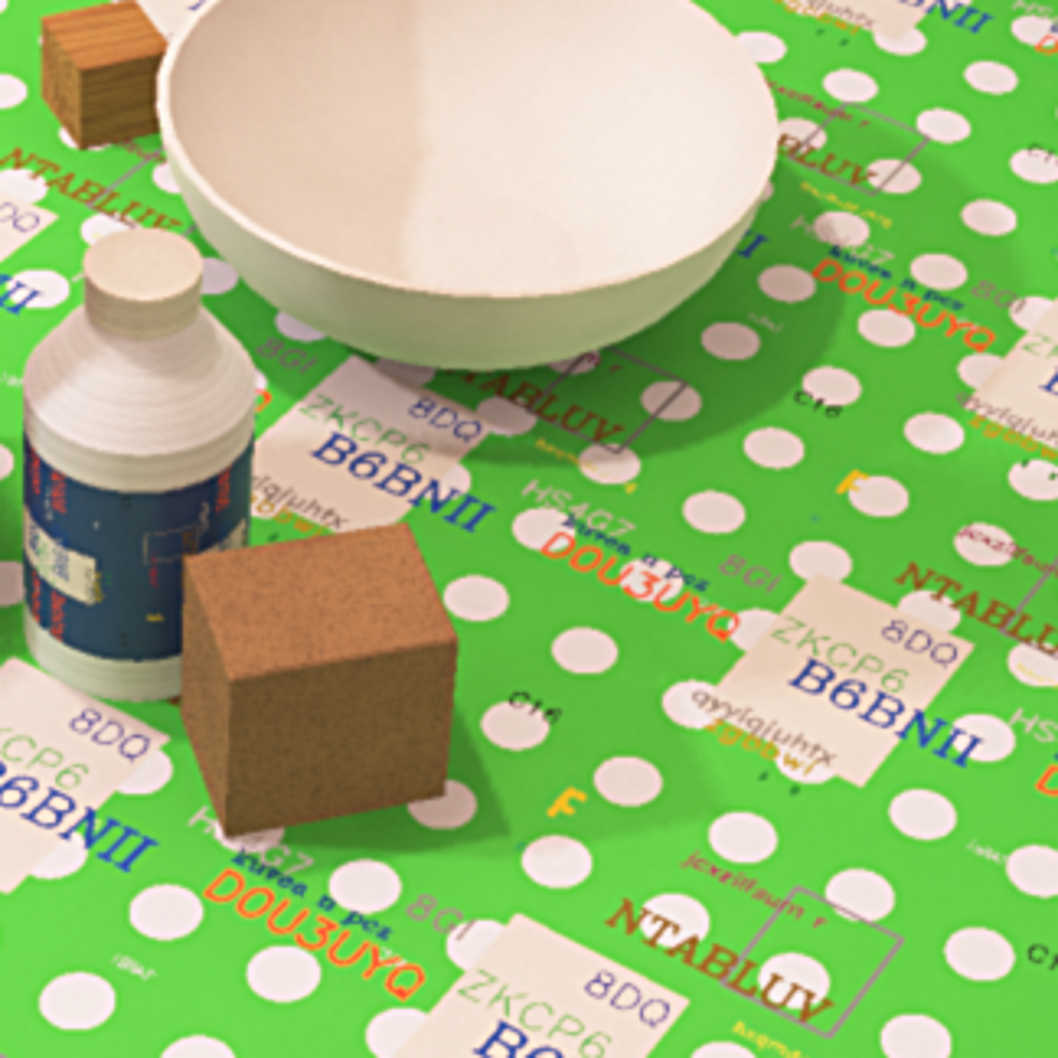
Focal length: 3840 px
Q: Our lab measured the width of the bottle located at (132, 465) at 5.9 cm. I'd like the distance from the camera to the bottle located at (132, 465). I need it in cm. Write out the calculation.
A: Actual size = 5.9 cm (as stated)
Edges: (24, 465), (253, 465)
Size in pixels = 253 - 24 = 229 px
Distance from the camera = focal length · actual size / size in pixels = 3840 · 5.9 / 229 = 98.9 cm
